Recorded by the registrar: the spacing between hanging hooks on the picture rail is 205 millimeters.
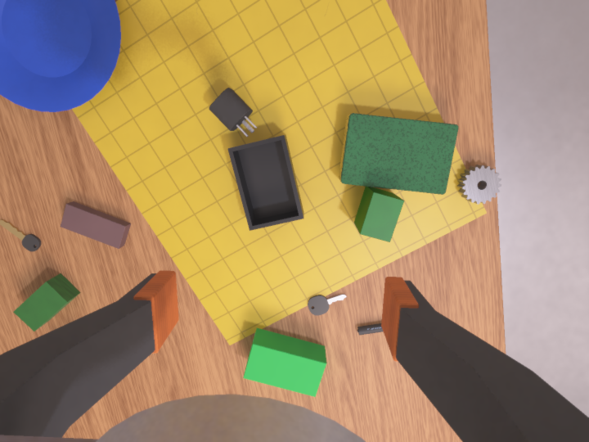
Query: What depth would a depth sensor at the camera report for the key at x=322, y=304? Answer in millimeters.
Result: 476
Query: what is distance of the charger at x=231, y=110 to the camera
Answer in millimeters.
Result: 395
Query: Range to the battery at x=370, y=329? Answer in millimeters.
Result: 476
